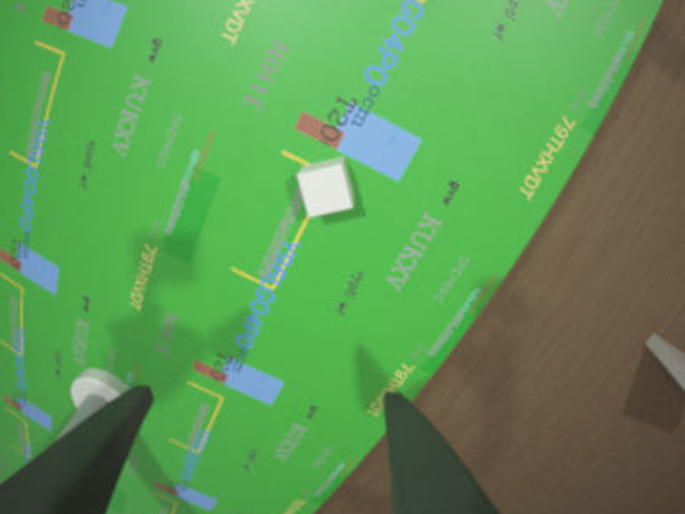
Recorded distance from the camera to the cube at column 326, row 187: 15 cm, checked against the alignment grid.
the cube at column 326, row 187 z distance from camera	15 cm.
